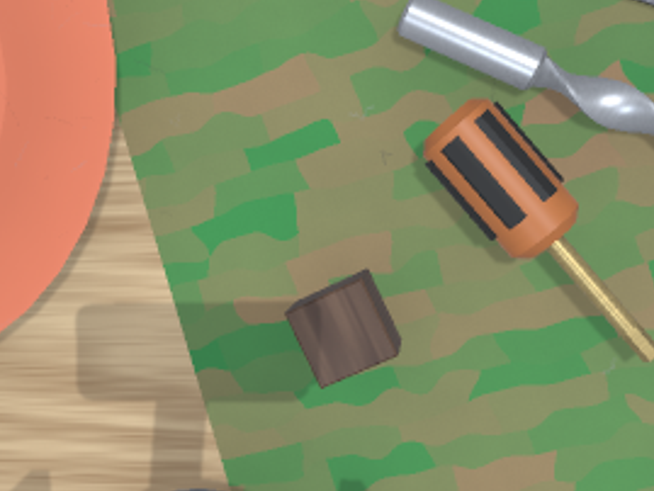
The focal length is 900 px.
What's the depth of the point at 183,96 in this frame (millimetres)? Depth: 266 mm.
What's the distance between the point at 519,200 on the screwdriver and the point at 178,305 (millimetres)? They're about 105 mm apart.
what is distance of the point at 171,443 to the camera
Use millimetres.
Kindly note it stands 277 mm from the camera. That's given as 277 mm.
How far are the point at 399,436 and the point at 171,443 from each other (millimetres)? Straight line: 72 mm.
